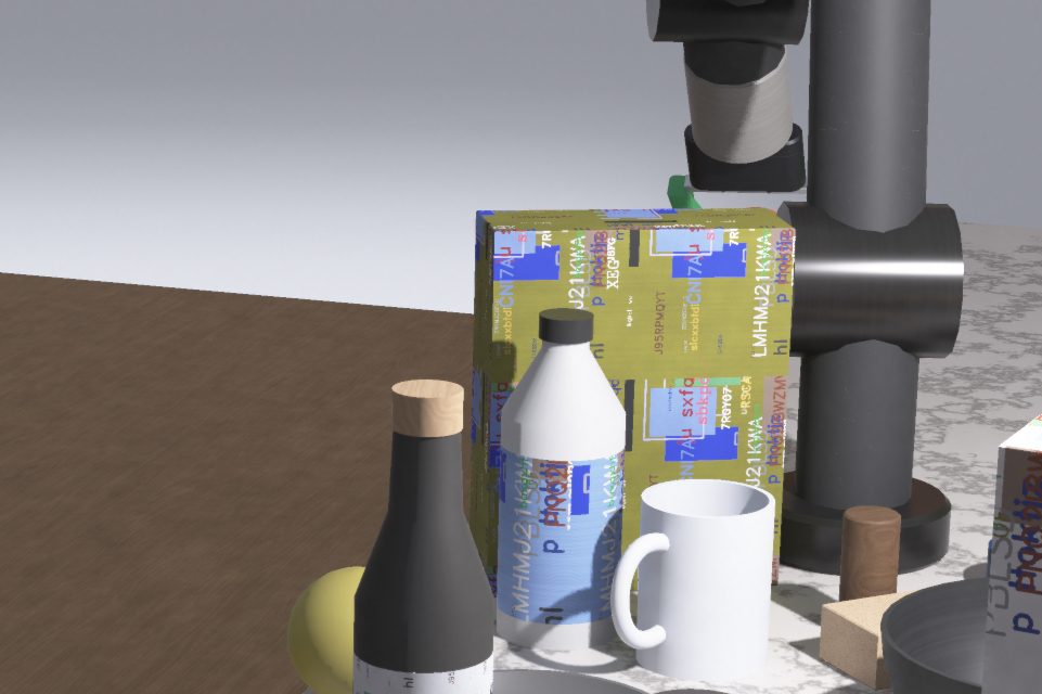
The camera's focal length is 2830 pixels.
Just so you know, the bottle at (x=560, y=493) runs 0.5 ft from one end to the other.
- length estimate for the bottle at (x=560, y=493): 0.5 ft
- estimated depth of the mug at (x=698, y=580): 4 ft
